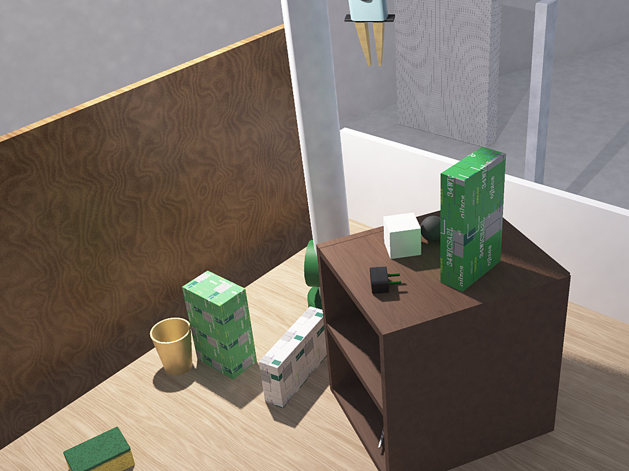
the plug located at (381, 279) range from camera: 109 cm
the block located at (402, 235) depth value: 115.2 cm
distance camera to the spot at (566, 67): 482.3 cm
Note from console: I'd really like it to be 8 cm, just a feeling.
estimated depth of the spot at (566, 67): 482.3 cm
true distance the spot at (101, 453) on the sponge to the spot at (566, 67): 427.5 cm
